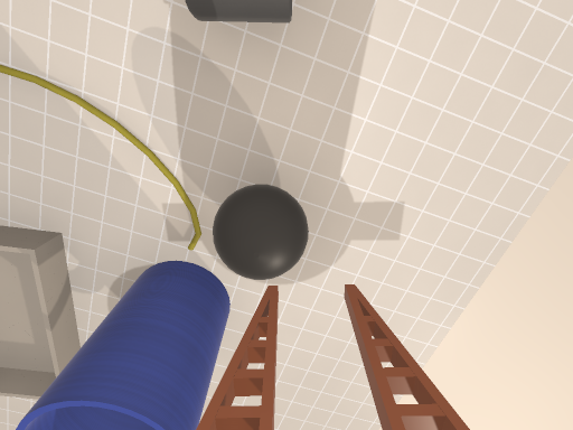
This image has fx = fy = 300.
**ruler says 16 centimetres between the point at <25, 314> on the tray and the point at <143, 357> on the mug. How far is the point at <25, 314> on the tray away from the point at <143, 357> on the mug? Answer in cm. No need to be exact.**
16

